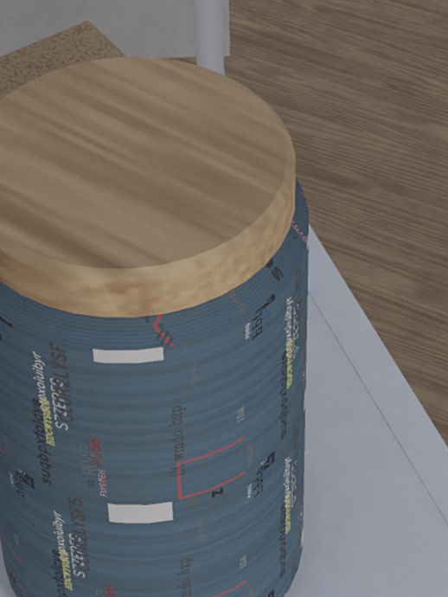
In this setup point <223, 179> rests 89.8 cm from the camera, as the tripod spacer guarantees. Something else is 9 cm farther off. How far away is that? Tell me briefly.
That would be 98.8 cm.
